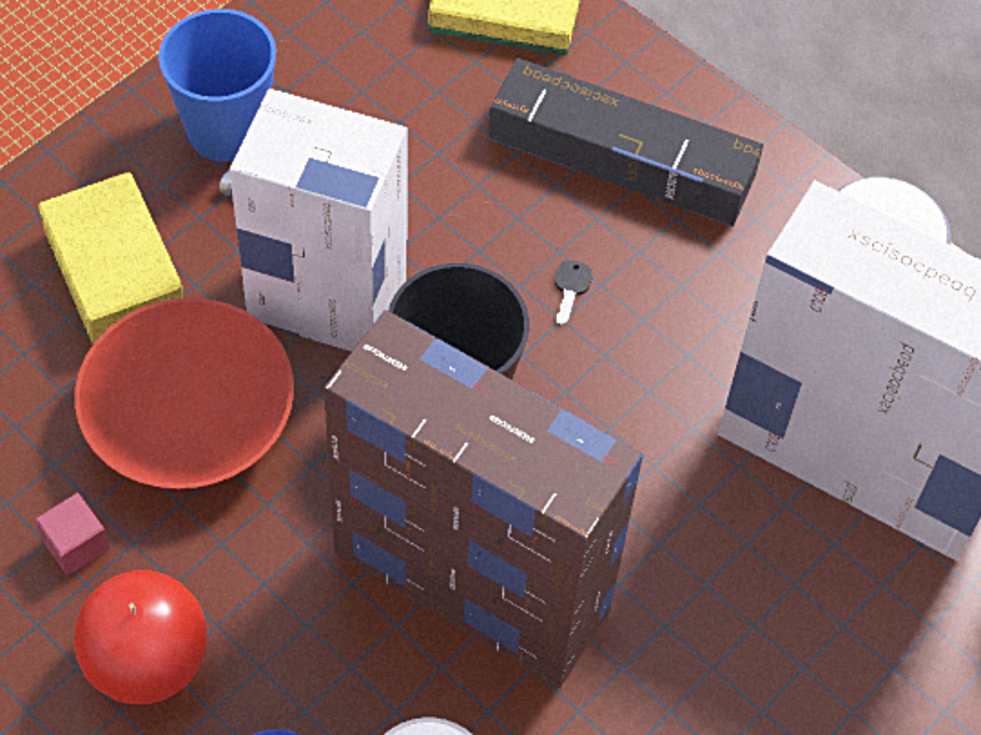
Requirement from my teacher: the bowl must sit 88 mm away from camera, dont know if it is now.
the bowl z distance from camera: 1288 mm
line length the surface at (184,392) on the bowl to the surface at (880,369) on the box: 434 mm
